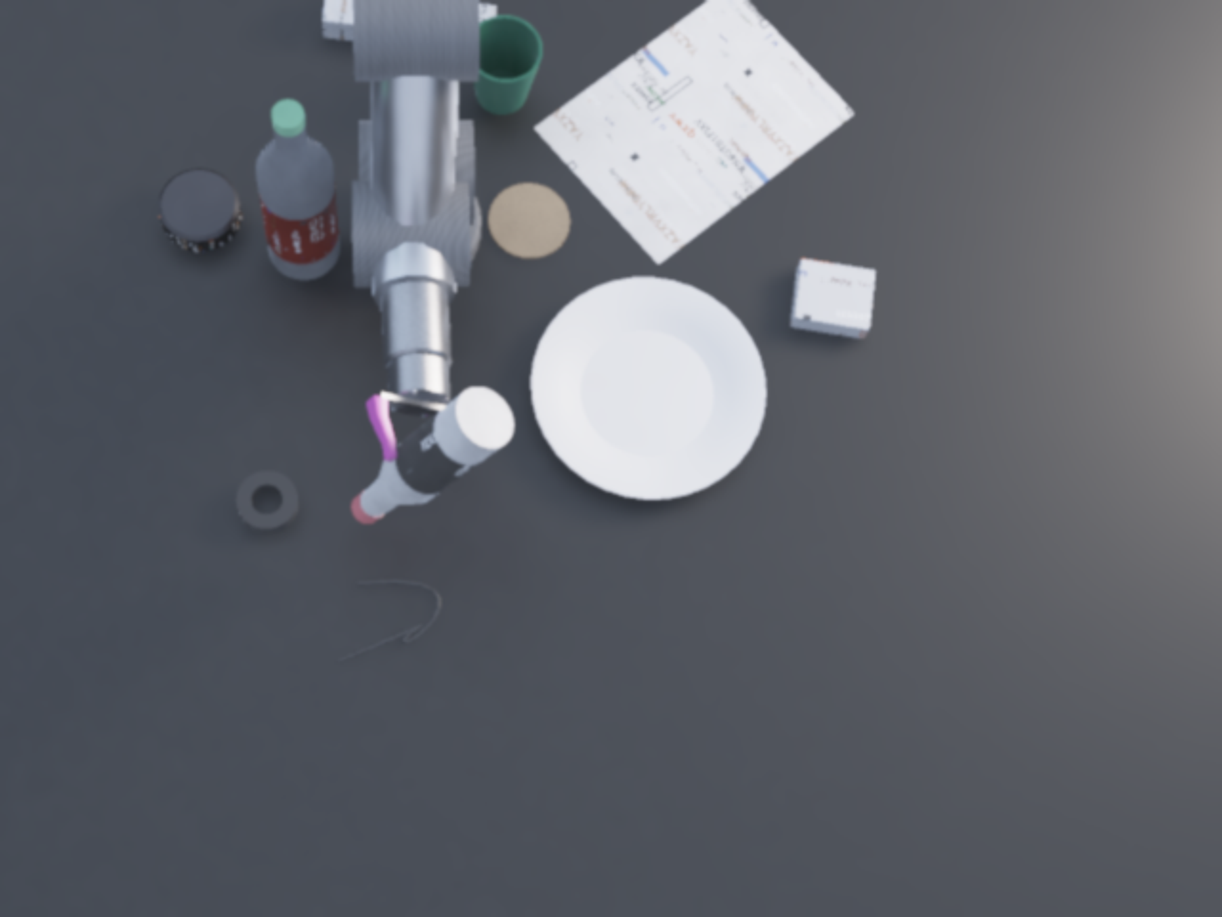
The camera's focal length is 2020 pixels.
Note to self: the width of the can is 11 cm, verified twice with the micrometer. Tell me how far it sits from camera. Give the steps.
Real size = 11.0 cm (from the question)
Edges: (159, 210), (239, 210)
Size in pixels = 239 - 159 = 80 px
Distance = focal length * real size / size in pixels = 2020 * 11.0 / 80 = 277.8 cm
